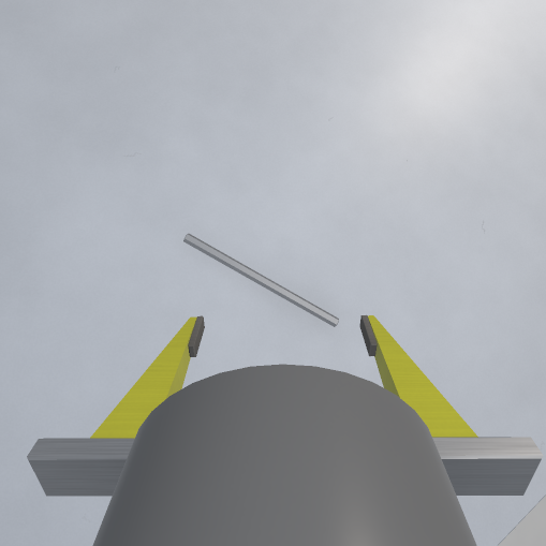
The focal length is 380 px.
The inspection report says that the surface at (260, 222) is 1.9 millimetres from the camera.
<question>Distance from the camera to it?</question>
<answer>About 185 millimetres, going by the photo. Is 1.9 millimetres a typo?</answer>
